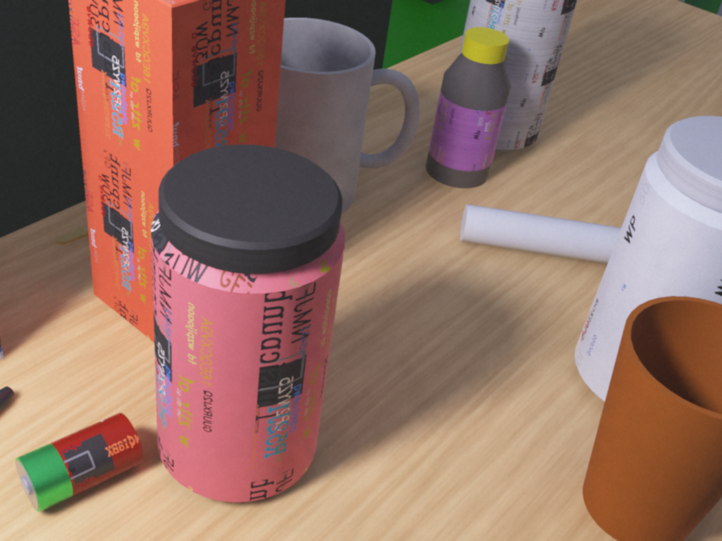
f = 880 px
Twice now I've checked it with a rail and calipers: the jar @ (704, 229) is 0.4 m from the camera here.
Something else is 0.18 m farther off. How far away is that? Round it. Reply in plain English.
It works out to 0.58 m.
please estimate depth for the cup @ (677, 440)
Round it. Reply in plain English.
That's 0.36 m.
